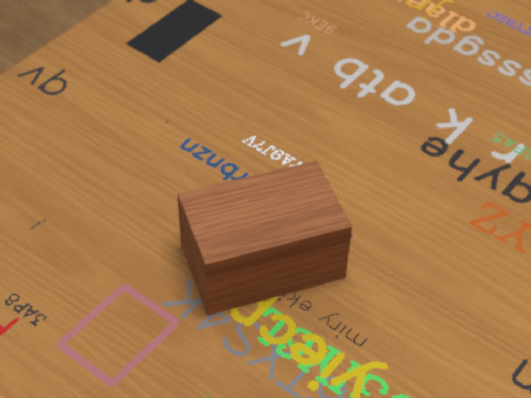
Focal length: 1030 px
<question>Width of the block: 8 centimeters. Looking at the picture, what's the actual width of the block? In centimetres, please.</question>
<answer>8 cm</answer>
